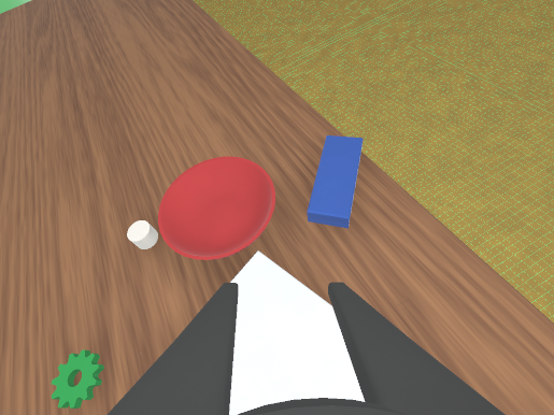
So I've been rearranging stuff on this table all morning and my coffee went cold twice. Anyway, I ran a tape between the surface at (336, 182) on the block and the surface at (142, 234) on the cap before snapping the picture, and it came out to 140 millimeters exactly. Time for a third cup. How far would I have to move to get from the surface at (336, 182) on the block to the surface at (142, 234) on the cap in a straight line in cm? 14 cm
